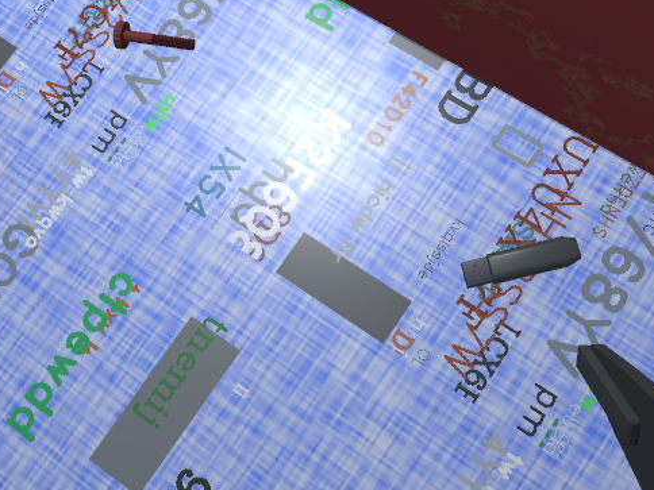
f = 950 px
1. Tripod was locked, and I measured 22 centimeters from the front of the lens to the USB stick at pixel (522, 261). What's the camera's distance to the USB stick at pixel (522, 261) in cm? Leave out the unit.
22
